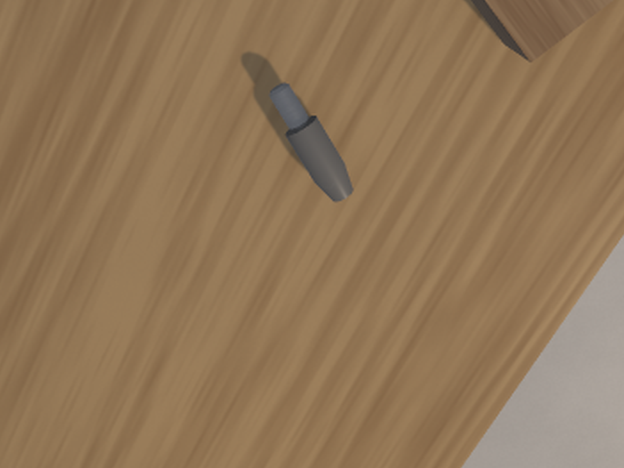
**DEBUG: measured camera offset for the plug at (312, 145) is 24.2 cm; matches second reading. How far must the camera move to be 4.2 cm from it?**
That would be 20 cm.

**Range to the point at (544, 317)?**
That's 28 cm.

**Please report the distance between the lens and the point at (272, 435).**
29.8 cm from the camera.

